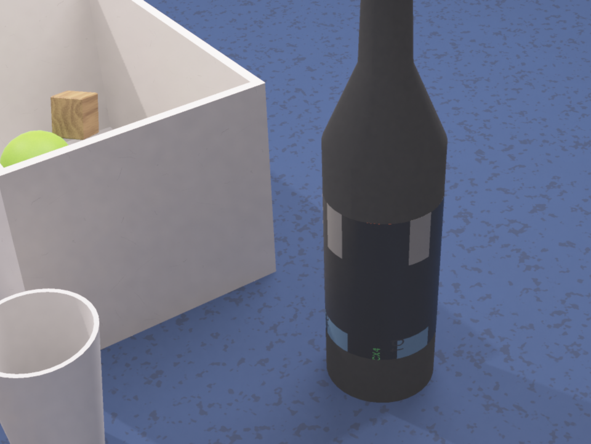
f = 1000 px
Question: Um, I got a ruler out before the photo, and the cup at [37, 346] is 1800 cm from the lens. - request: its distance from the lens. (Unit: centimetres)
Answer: I think there's been a mix-up: it looks like 64.1 cm, not 1800 cm.

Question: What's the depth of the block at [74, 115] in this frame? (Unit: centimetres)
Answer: 81.5 cm

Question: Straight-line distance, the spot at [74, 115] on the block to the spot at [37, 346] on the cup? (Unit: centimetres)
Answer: 24.3 cm

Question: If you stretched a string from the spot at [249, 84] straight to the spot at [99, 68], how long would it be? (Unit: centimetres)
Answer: 30.5 cm

